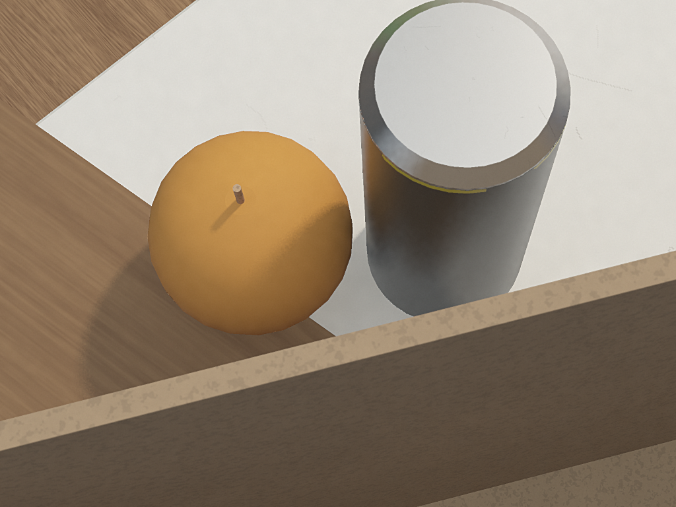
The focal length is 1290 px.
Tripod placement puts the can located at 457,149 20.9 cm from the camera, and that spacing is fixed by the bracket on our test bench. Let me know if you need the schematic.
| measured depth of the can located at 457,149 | 20.9 cm |
